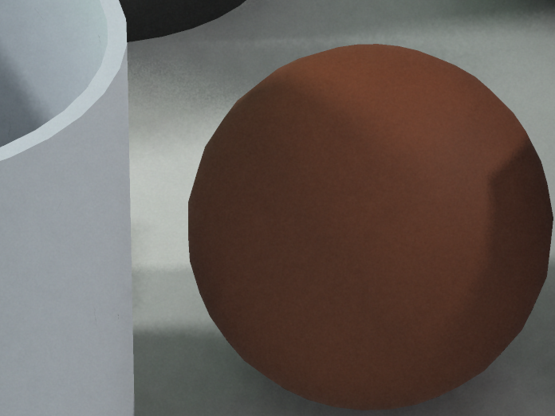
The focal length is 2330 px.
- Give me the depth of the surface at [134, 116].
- 51.4 cm
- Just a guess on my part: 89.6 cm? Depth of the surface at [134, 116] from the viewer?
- 51.4 cm
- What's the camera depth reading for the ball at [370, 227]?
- 39.4 cm
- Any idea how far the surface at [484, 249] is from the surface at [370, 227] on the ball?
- 2.1 cm
